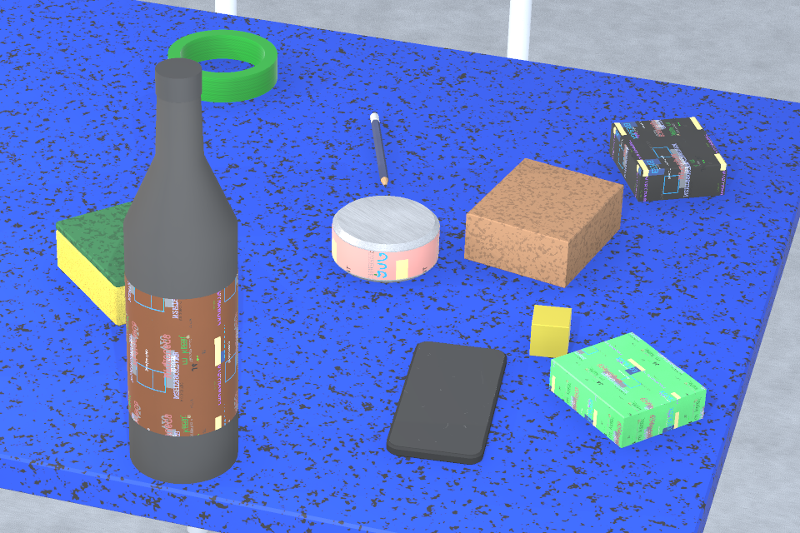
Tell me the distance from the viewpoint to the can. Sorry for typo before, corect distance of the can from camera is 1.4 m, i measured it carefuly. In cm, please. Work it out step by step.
Depth = 140.0 cm (given)
No estimate is needed, so the answer is 140.0 cm.
